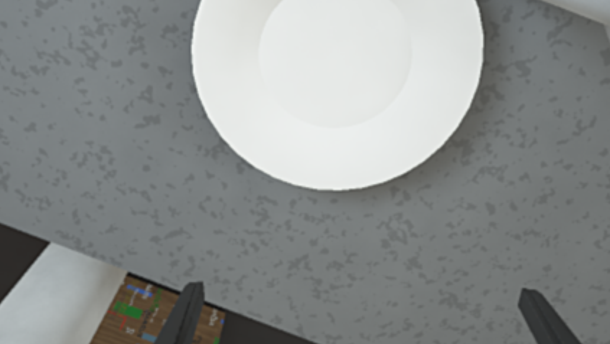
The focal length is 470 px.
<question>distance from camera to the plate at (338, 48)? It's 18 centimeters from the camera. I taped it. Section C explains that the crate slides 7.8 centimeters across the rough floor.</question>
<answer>18 centimeters</answer>
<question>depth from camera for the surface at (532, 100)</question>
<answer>~19.1 centimeters</answer>
